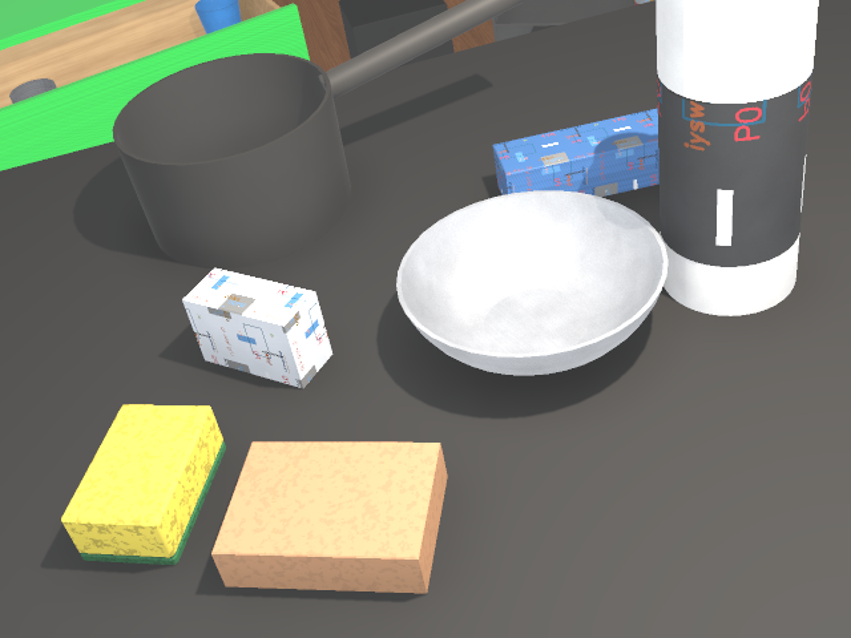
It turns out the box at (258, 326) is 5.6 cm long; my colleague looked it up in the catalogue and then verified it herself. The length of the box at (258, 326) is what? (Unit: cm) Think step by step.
Physical size = 5.6 cm (your figure)
So the length is 5.6 cm.
